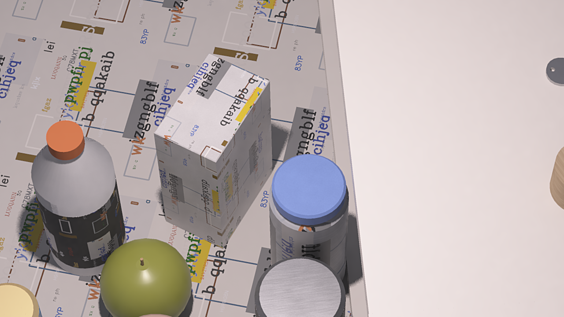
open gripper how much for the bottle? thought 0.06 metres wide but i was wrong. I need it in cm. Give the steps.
Depth ≈ 145.3 cm
Edge pixels: (39, 207), (117, 188)
Span in the image = √((117 − 39)² + (207 − 188)²) = 80 px
Focal length ≈ 1740 px
True span = depth × span in the image ÷ focal length = 145.3 × 80 ÷ 1740 = 6.7 cm
